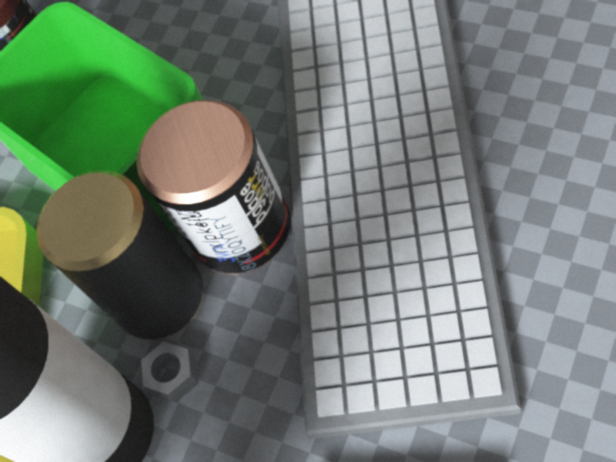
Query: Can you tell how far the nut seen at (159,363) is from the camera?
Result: About 0.594 m from the camera.
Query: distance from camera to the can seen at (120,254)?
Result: Roughly 0.51 m.
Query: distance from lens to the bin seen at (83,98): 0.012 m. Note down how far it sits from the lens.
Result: 0.012 m can't be right. It looks like about 0.722 m.
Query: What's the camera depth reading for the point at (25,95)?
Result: Looks like 0.679 m.
